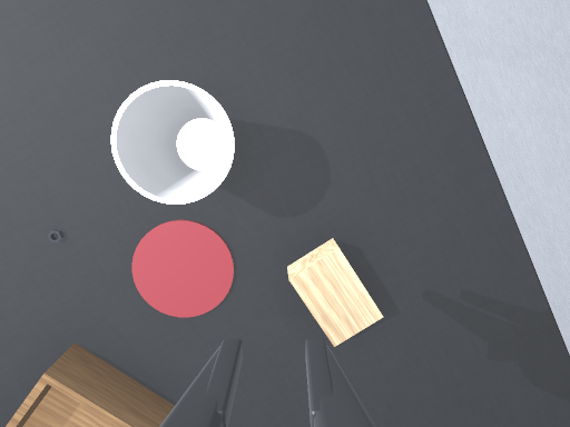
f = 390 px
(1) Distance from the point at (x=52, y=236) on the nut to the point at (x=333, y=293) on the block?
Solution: 236 mm
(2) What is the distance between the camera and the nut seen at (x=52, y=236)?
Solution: 322 mm
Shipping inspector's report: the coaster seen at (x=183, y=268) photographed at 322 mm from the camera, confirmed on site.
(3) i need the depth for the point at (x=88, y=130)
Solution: 305 mm
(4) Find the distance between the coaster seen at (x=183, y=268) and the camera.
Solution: 322 mm
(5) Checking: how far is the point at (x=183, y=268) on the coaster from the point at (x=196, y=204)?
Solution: 55 mm
